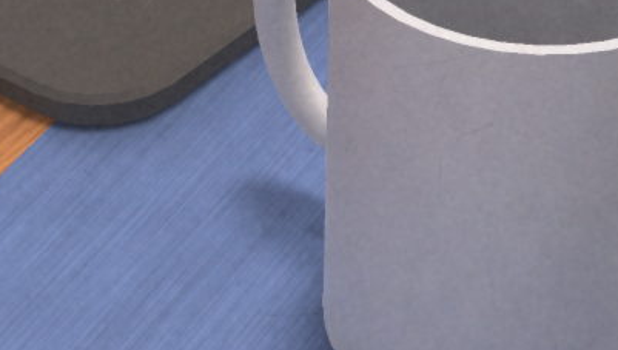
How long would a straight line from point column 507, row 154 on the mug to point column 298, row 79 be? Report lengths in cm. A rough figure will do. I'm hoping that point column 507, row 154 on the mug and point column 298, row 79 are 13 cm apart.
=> 10 cm
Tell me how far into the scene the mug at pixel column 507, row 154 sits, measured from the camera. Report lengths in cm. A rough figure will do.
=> 48 cm
